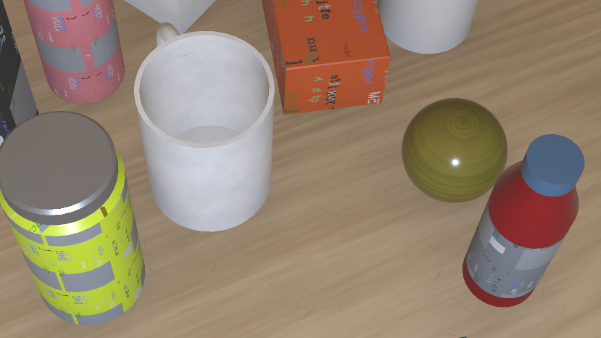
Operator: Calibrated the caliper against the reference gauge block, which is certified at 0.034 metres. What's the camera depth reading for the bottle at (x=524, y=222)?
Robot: 0.574 metres
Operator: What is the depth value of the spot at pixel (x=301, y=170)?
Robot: 0.707 metres
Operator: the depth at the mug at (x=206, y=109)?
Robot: 0.699 metres
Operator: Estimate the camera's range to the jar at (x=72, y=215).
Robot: 0.526 metres
